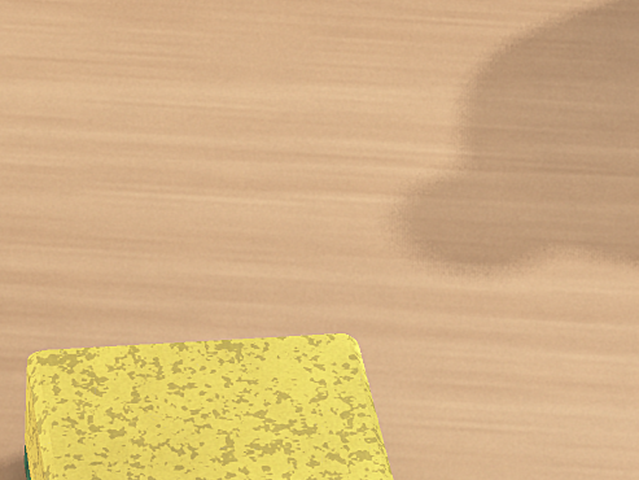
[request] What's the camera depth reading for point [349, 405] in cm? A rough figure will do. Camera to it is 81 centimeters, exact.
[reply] 81
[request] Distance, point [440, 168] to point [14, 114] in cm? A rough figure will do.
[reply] 10
